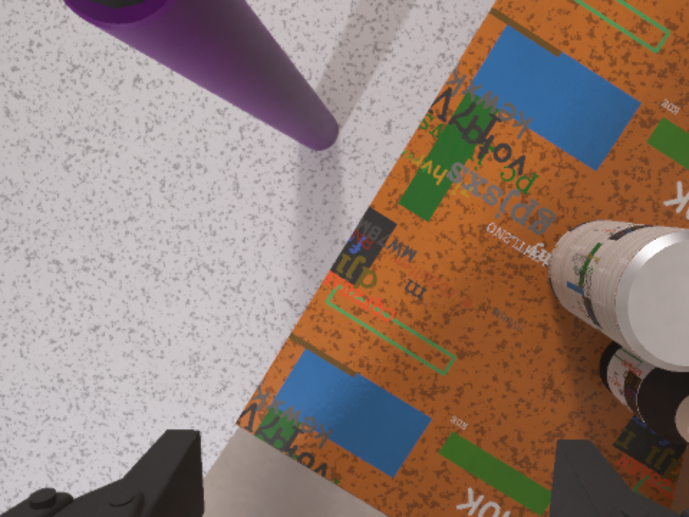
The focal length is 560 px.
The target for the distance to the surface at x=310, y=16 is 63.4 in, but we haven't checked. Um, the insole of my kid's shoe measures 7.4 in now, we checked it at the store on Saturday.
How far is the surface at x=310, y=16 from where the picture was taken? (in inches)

about 48 in

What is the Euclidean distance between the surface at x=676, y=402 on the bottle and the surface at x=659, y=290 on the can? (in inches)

about 3.2 in

